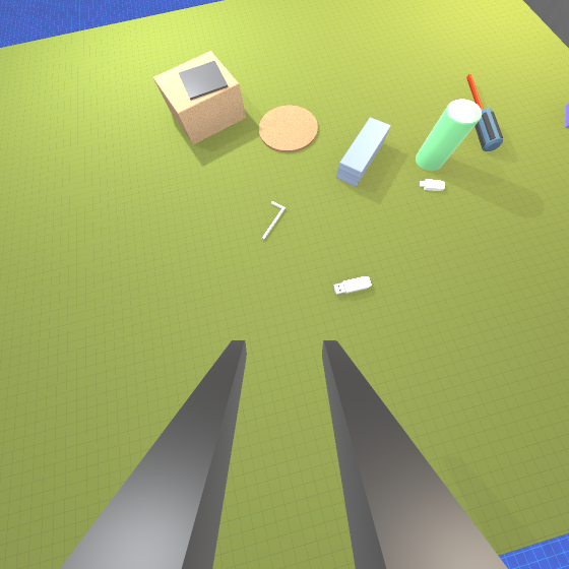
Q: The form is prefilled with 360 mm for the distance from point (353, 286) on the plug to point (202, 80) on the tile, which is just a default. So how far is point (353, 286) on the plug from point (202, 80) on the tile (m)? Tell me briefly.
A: roughly 0.349 m
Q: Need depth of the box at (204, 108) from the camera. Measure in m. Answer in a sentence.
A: The depth is 0.313 m.
